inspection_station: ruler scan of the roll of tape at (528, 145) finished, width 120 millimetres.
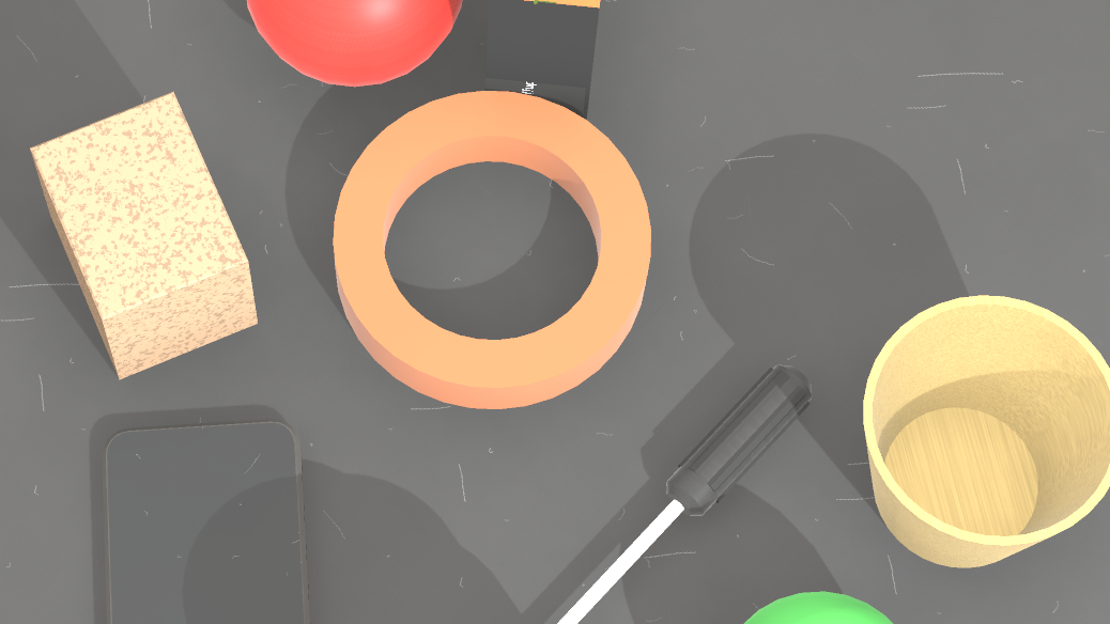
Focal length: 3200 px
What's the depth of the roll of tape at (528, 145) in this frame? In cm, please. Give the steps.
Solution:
True size = 12.0 cm (given)
Endpoints: (334, 250), (650, 250)
Size in pixels = 650 - 334 = 316 px
Depth = focal length · true size / size in pixels = 3200 · 12.0 / 316 = 121.5 cm
